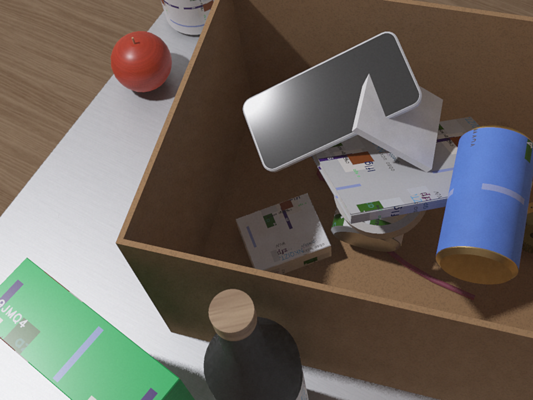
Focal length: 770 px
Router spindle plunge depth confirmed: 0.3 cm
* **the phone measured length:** 15.9 cm
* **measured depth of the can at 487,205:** 62 cm
